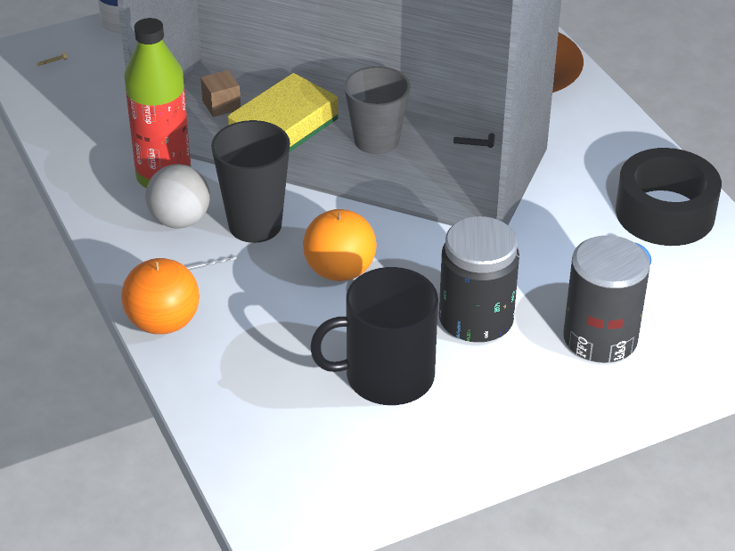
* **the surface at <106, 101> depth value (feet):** 6
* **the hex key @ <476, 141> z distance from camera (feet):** 6
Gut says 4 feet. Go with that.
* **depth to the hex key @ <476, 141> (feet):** 6
